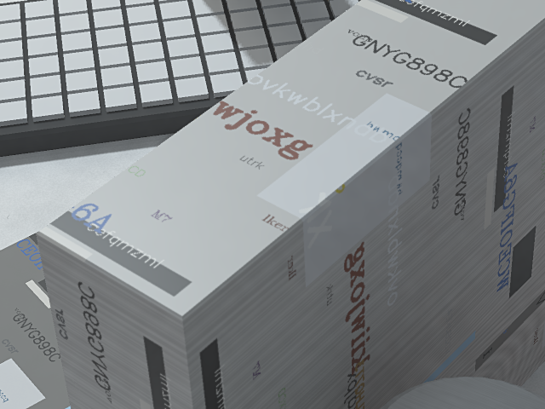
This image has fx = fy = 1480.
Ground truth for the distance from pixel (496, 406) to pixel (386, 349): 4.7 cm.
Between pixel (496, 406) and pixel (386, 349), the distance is 4.7 cm.
